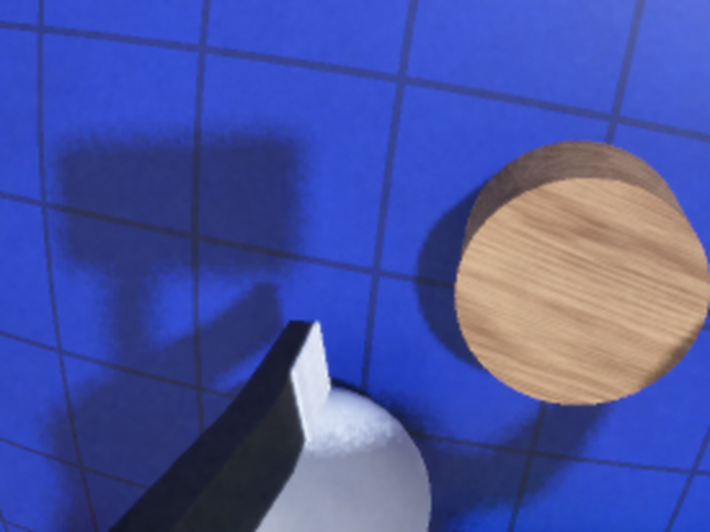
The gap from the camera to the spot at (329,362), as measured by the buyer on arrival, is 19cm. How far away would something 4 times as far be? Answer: 76cm
